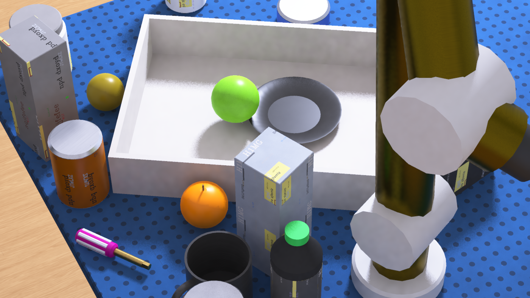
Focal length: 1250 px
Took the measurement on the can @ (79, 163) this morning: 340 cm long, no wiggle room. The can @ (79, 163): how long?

It looks closer to 13 cm, so I'd double-check that 340 cm.

